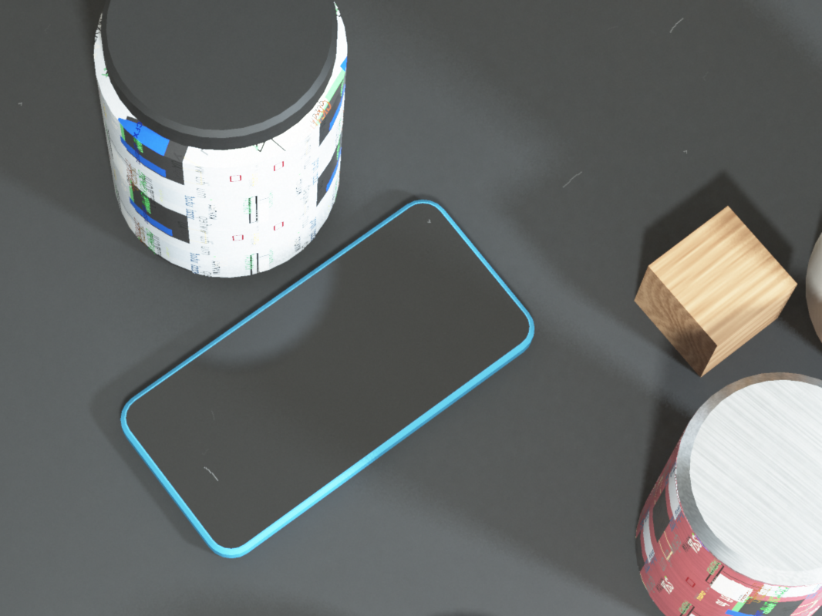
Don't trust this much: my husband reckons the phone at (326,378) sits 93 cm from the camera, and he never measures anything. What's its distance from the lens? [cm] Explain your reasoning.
Physical span ~ 15.2 cm
Edge pixels: (167, 491), (485, 260)
Span in pixels = sqrt((485 - 167)**2 + (491 - 260)**2) = 393 px
Focal length ~ 2540 px
Depth = focal length * physical span / span in pixels = 2540 * 15.2 / 393 = 98.2 cm
